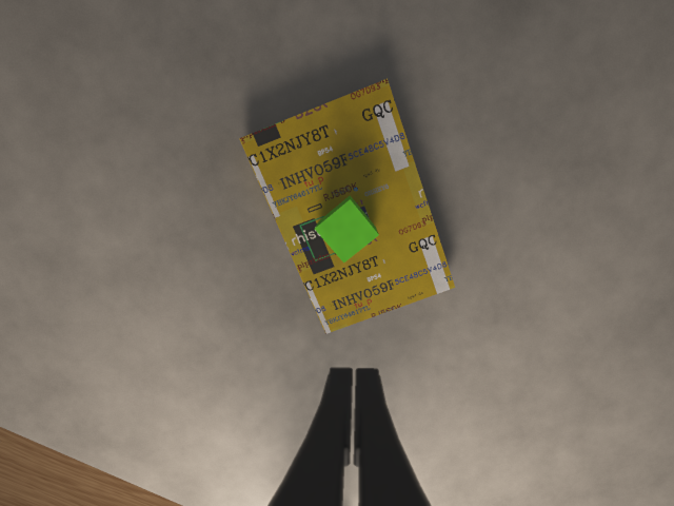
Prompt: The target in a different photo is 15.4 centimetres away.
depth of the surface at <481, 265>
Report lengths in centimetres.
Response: 31.6 cm

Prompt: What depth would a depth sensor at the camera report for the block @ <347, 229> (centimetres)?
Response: 25.7 cm

